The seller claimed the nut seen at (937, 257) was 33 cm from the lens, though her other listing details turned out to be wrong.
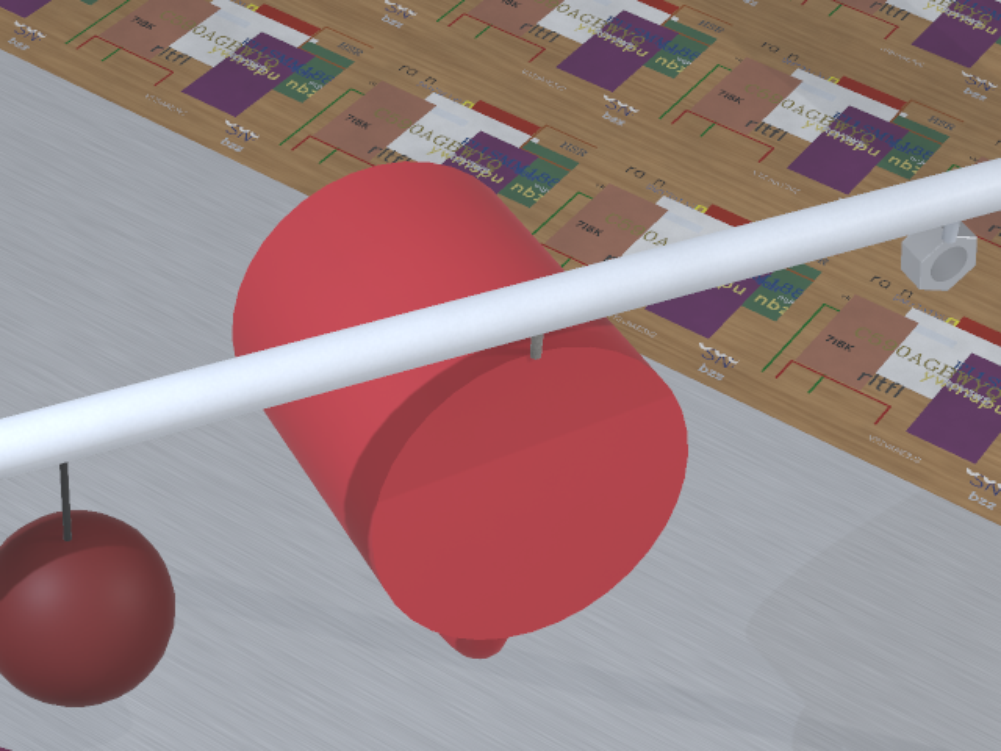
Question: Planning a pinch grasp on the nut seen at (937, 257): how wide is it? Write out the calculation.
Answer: Distance ≈ 65.6 cm
Opposite edges: (901, 269), (975, 249)
Apparent size = sqrt((975 - 901)^2 + (269 - 249)^2) = 77 px
Focal length ≈ 2730 px
True size = distance * apparent size / focal length = 65.6 * 77 / 2730 = 1.9 cm
